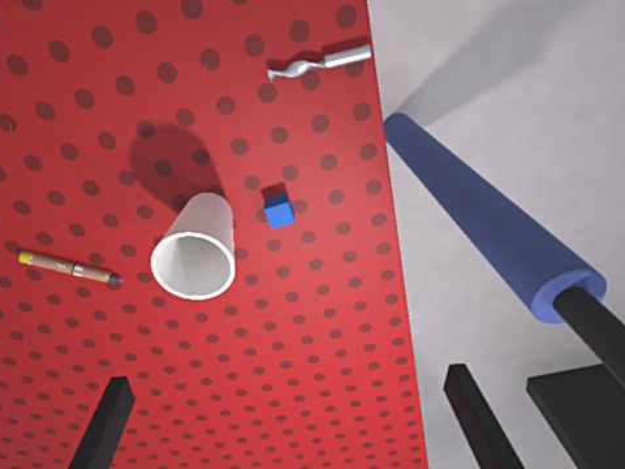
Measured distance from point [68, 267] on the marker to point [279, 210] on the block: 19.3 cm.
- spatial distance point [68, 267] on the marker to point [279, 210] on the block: 19.3 cm.
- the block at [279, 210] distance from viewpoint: 29.1 cm.
